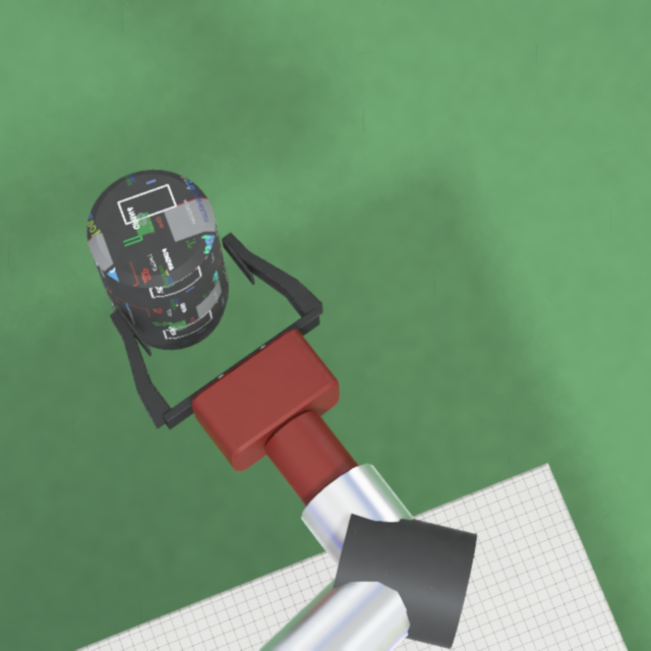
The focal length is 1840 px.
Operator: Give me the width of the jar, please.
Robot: Something like 3.2 inches.
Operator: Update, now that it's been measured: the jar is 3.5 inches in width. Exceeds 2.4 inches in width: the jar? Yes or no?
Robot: yes
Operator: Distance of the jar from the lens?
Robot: That's 51.9 inches.
